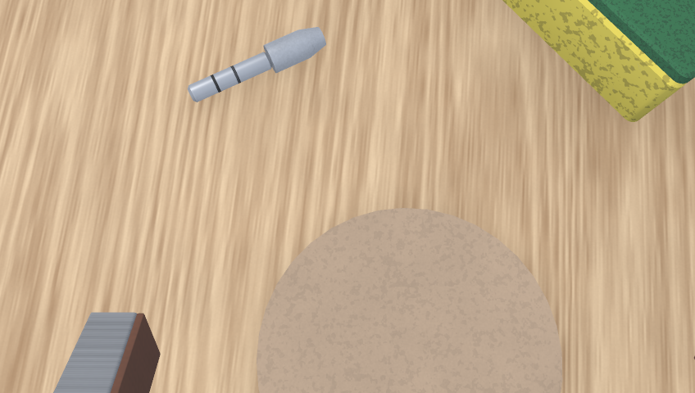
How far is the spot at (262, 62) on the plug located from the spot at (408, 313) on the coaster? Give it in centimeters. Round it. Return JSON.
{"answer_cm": 10}

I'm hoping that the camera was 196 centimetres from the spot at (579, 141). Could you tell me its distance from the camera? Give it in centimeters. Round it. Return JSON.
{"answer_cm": 22}

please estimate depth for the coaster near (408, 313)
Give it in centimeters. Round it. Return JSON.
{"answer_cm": 20}

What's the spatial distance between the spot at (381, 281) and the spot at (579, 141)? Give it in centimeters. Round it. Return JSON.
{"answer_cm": 9}

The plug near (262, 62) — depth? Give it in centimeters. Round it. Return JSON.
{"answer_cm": 21}

